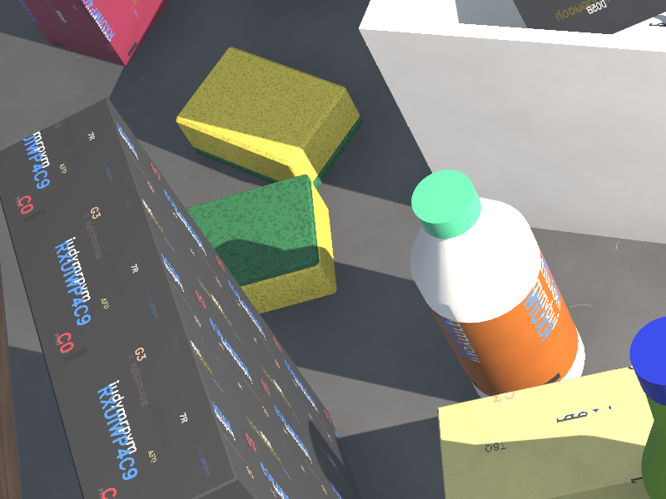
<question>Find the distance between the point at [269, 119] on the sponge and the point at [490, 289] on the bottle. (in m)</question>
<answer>0.258</answer>
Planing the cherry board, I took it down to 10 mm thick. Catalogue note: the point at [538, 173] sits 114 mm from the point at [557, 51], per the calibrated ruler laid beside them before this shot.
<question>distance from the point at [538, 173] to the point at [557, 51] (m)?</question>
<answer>0.114</answer>
